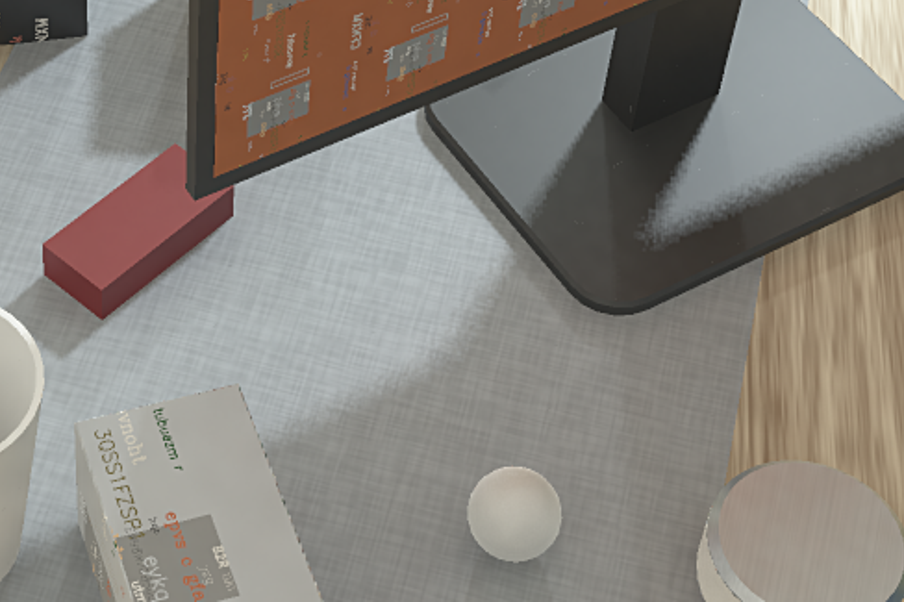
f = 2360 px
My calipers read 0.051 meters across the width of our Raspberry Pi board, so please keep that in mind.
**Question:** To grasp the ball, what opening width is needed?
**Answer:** about 0.039 meters

